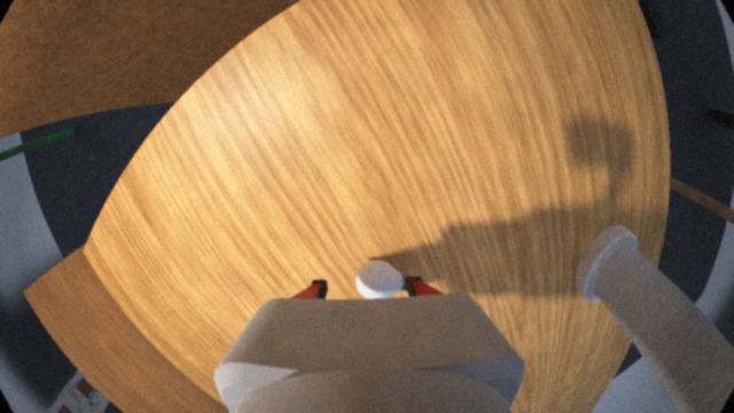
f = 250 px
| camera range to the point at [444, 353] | 5.2 centimetres |
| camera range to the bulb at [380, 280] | 17.3 centimetres |
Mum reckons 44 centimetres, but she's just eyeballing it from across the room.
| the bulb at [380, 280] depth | 17.3 centimetres |
